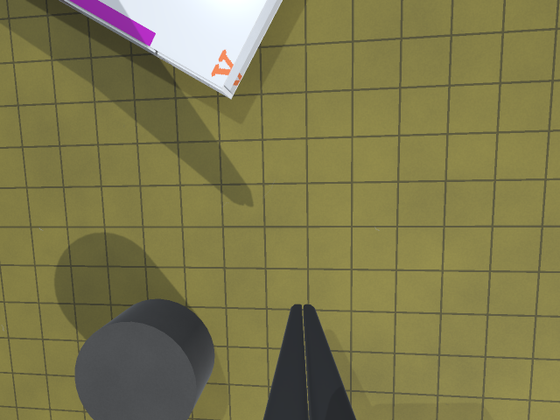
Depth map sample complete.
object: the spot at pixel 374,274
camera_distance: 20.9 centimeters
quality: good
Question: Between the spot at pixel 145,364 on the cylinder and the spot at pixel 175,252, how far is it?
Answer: Straight line: 7 centimeters.

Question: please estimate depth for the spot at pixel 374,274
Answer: 20.9 centimeters from the camera.

